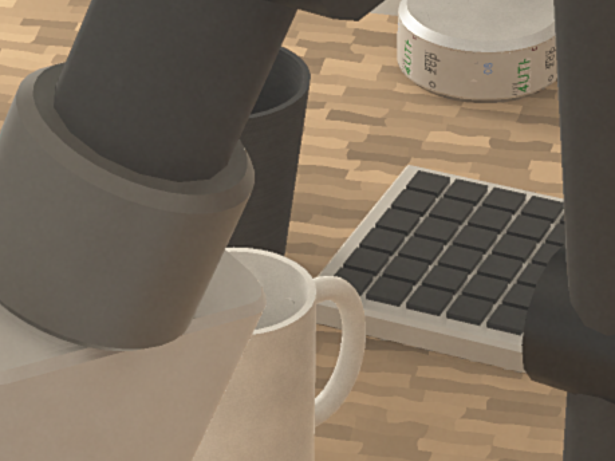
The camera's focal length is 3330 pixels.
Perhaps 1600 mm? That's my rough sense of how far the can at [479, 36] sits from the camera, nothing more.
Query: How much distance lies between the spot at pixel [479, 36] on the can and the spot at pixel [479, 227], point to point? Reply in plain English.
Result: Around 151 mm, point to point.
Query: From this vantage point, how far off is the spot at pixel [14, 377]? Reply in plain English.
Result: It's 740 mm away.
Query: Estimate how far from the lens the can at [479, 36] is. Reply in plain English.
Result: 1645 mm or so.
